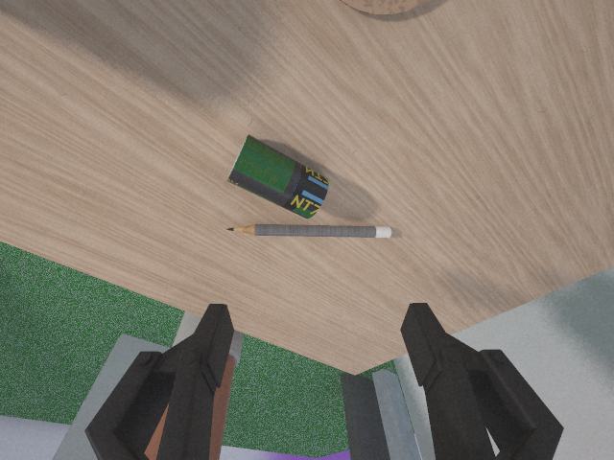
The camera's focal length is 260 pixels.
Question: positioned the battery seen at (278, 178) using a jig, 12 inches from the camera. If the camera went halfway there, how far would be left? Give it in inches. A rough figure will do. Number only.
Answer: 6

